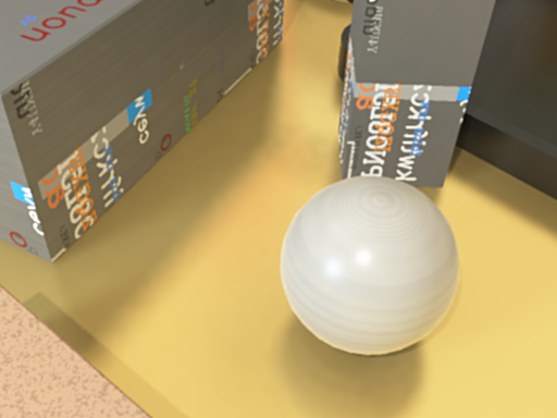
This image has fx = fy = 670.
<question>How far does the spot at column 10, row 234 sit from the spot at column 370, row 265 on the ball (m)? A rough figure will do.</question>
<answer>0.14 m</answer>
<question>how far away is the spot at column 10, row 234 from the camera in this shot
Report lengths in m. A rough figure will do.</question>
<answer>0.25 m</answer>
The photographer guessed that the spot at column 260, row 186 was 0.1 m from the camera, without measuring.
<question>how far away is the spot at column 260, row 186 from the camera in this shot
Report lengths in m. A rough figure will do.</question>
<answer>0.28 m</answer>
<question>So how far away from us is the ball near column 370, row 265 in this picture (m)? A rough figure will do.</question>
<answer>0.19 m</answer>
